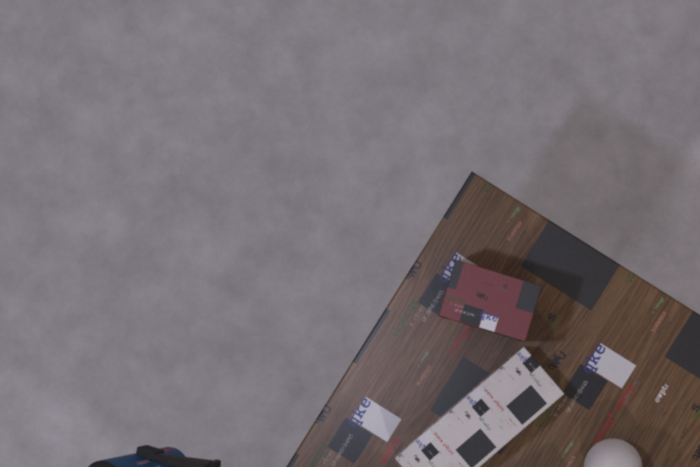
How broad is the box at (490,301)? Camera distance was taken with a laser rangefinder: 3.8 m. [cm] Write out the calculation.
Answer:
Distance from the camera = 380.0 cm (from the question)
Edges: (481, 329), (498, 273)
Apparent size = √((498 − 481)² + (329 − 273)²) = 59 px
Focal length ≈ 3130 px
Real size = distance from the camera × apparent size / focal length = 380.0 × 59 / 3130 = 7.2 cm
